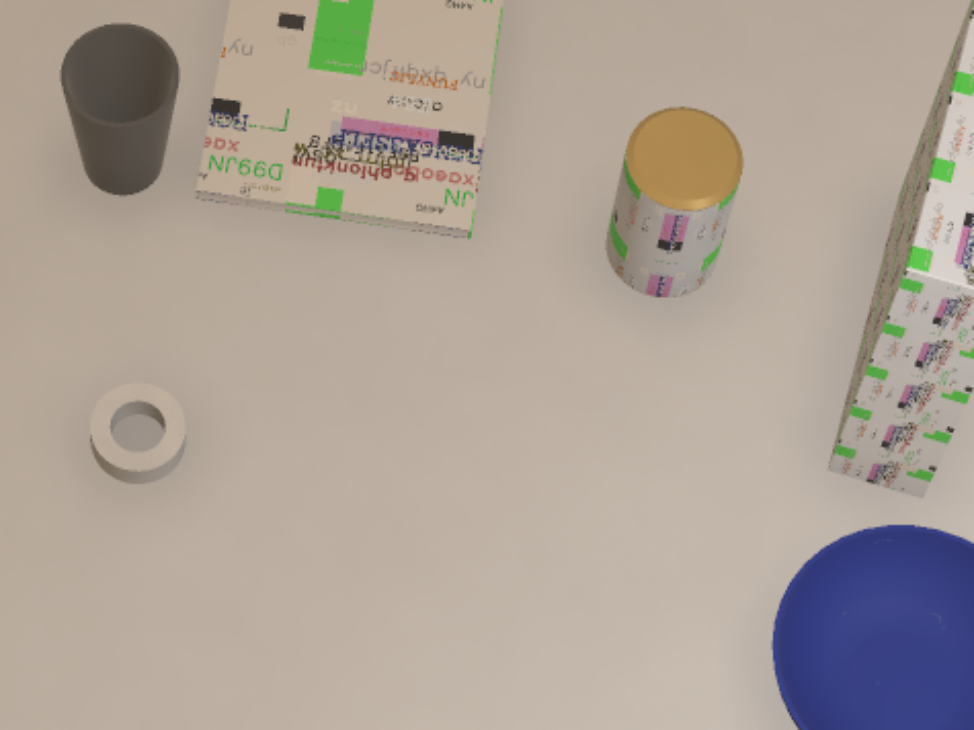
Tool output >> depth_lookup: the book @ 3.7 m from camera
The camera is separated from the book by 3.7 m.
